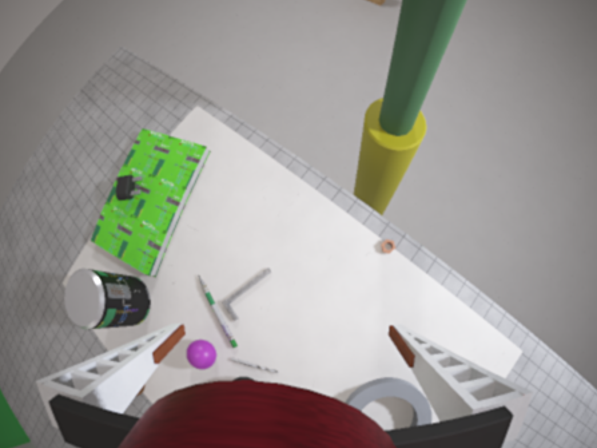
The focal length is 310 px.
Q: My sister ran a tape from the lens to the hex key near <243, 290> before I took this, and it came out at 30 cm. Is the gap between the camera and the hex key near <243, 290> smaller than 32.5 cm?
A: Yep.
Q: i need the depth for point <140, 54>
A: That's 139 cm.
